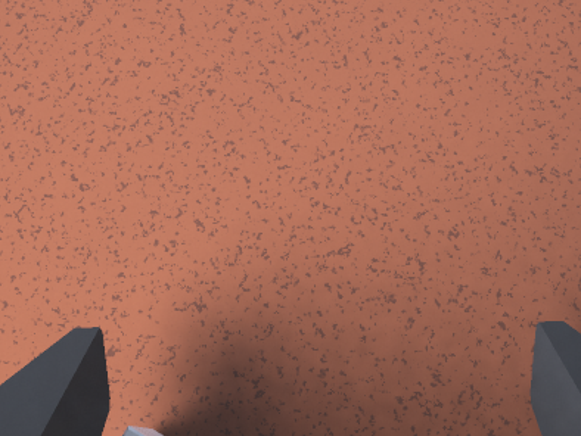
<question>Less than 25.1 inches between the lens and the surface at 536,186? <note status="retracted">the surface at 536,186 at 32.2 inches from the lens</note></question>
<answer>yes</answer>
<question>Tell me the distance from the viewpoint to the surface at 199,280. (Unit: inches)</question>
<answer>The surface at 199,280 sits about 6.2 inches away.</answer>
